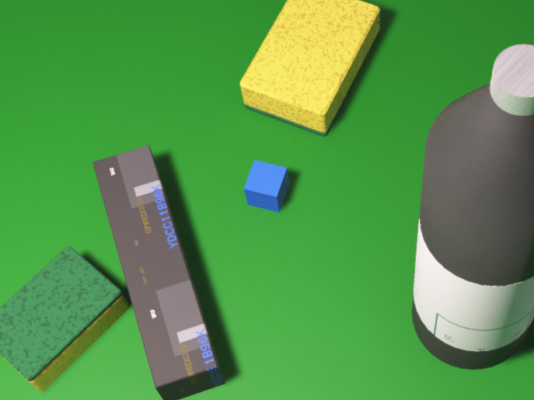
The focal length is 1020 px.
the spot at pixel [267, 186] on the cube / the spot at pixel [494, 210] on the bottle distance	29 centimeters
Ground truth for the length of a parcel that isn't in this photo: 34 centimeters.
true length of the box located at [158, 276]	19.1 centimeters
